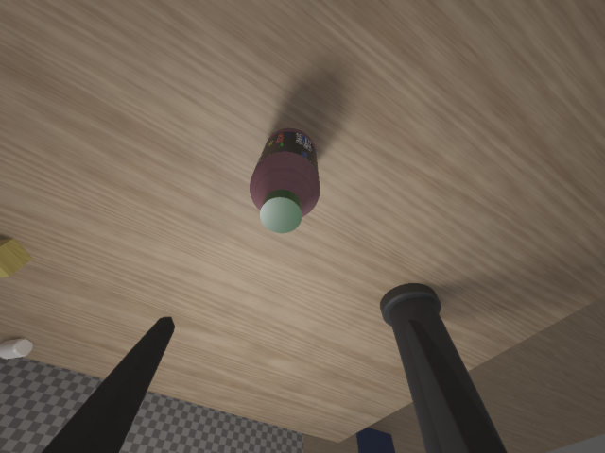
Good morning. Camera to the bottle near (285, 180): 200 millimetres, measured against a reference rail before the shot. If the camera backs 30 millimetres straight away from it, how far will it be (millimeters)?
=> 230 millimetres.
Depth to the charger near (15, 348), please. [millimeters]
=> 476 millimetres.
